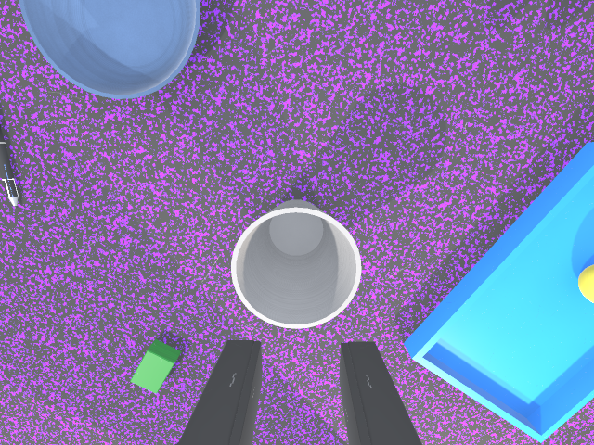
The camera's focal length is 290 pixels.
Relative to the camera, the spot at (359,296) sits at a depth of 28.9 centimetres.
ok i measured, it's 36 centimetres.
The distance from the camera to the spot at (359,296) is 36 centimetres.
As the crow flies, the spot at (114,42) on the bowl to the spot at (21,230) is 23.7 centimetres.
